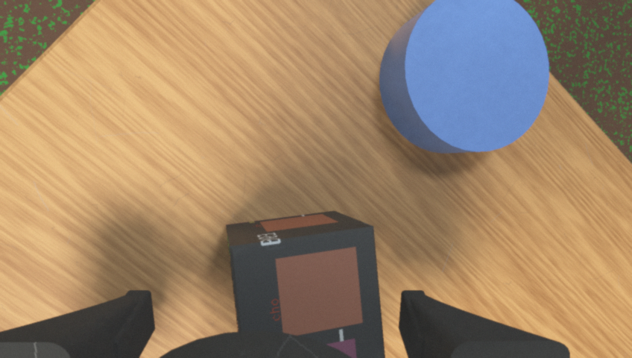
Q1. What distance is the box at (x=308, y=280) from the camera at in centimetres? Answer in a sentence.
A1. I'd estimate 11.9 centimetres.

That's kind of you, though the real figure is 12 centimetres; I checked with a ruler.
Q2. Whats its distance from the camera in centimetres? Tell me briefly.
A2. Using the given value, 12 centimetres.

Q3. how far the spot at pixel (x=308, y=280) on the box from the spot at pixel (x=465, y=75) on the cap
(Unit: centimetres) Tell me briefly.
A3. Straight line: 9.2 centimetres.

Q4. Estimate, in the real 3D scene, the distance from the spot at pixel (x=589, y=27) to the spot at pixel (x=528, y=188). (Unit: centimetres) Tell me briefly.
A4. 131.9 centimetres

